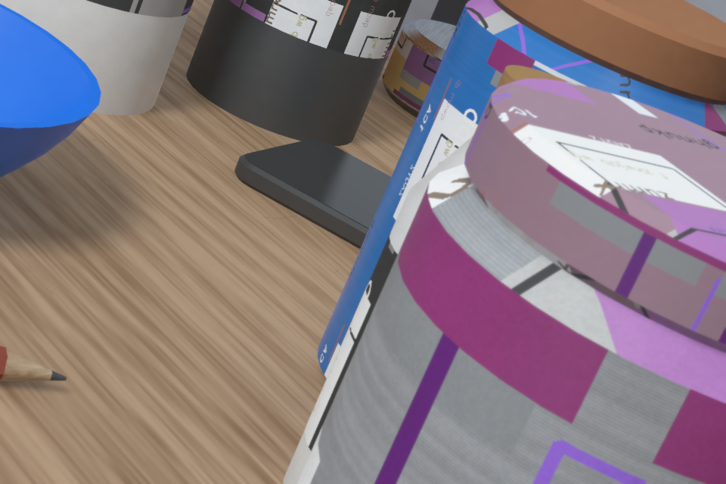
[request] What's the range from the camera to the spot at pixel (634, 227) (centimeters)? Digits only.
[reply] 24.1
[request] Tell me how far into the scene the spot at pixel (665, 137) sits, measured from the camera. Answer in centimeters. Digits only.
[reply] 29
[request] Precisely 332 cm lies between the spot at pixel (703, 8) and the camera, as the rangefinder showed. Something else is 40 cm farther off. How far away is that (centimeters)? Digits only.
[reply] 372
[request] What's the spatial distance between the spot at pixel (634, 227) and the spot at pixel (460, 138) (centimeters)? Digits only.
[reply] 20.6
